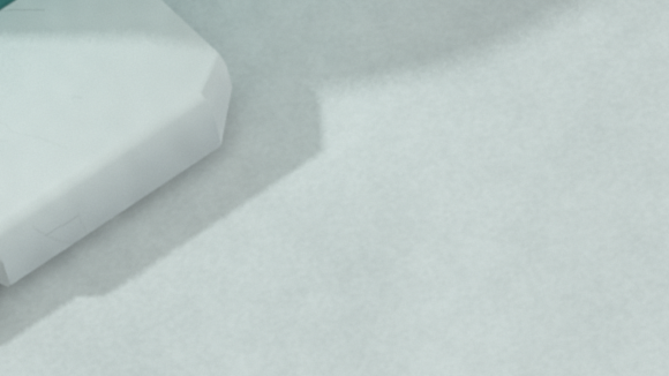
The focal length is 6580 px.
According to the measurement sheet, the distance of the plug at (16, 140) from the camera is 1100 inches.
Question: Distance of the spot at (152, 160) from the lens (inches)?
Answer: Approx. 31.5 inches.

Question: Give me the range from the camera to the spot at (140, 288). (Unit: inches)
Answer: Approx. 31.3 inches.

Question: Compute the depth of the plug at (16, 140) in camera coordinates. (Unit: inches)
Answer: It looks closer to 31.5 inches, so I'd double-check that 1100 inches.

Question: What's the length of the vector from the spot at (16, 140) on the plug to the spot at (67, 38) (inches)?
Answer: Approx. 0.7 inches.

